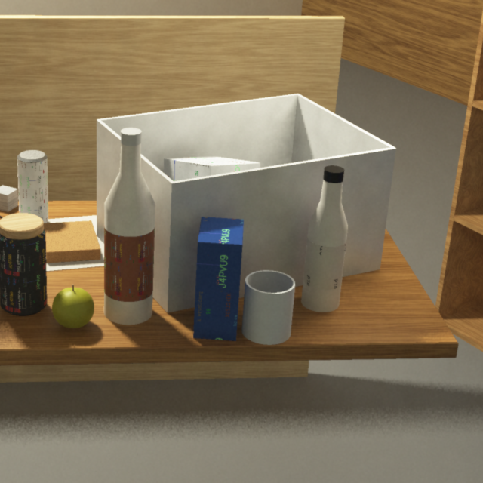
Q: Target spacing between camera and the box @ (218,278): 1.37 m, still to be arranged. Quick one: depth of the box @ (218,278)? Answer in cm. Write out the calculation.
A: Actual span ≈ 18.1 cm
Endpoints: (213, 338), (221, 218)
Span in pixels = sqrt((221 - 213)^2 + (338 - 218)^2) = 120 px
Focal length ≈ 1070 px
Depth = focal length * actual span / span in pixels = 1070 * 18.1 / 120 = 161.4 cm
